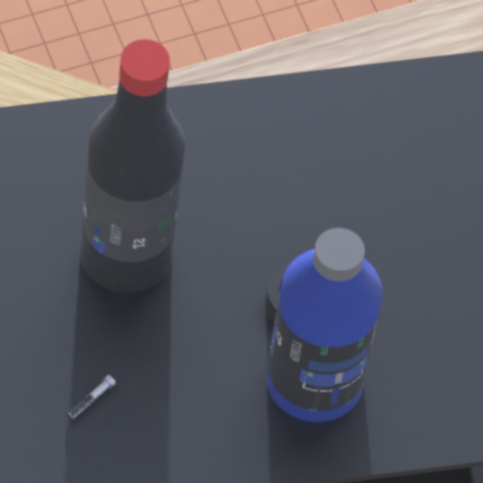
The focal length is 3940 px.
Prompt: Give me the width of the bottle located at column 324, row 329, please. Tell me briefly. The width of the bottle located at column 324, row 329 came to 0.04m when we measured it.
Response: 0.04m

